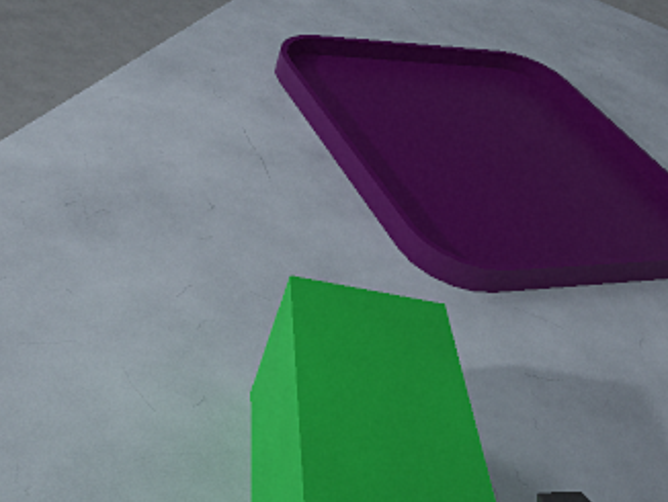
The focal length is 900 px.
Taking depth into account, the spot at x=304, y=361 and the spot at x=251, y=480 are 6.2cm apart.
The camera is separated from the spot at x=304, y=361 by 29.1cm.
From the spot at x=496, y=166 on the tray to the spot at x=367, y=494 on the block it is 35.5cm.
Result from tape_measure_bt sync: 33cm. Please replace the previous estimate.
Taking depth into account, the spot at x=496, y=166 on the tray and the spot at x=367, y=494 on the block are 33cm apart.
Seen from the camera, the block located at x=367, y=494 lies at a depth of 23.6cm.
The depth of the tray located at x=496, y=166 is 53.3cm.
